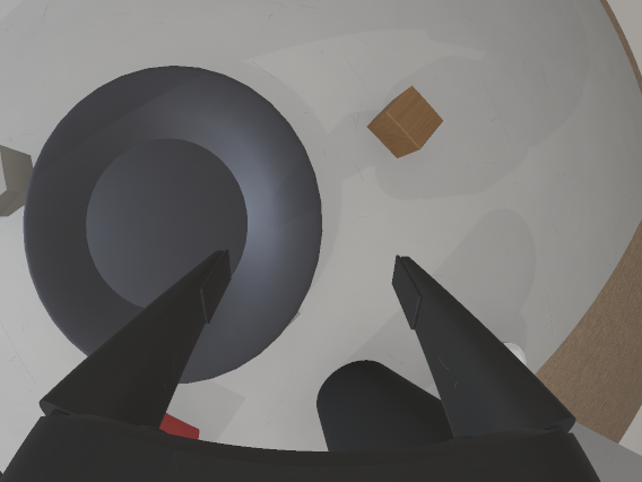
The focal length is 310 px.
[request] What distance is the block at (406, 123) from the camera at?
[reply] About 14.9 centimeters.
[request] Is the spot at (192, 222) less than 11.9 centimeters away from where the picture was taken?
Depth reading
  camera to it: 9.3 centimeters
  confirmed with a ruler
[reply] Yes.
